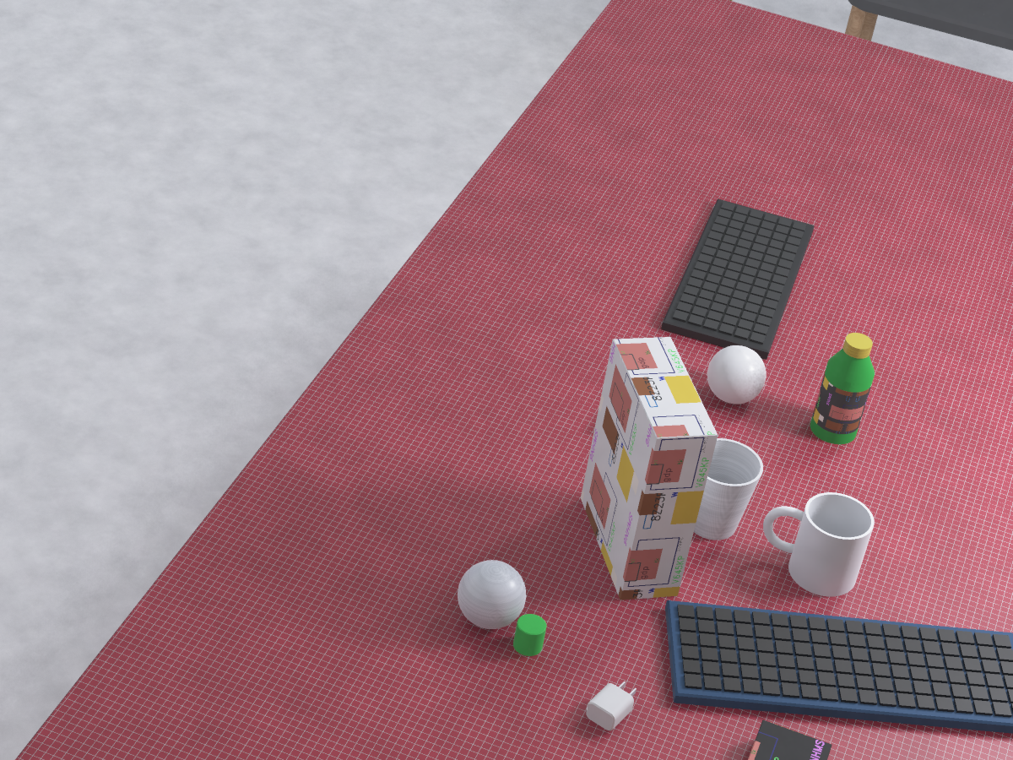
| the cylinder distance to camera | 6.4 ft |
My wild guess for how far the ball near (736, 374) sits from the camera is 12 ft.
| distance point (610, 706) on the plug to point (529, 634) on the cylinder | 0.4 ft |
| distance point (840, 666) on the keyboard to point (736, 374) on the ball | 1.4 ft |
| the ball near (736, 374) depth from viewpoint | 7.5 ft |
